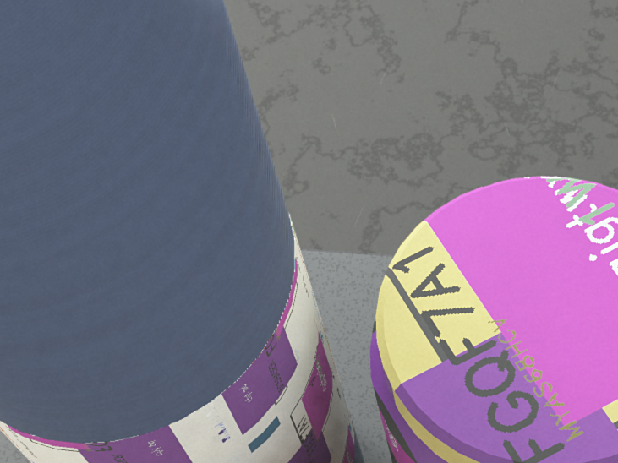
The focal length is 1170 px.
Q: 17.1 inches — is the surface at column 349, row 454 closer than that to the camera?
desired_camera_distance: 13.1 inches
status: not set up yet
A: Yes.
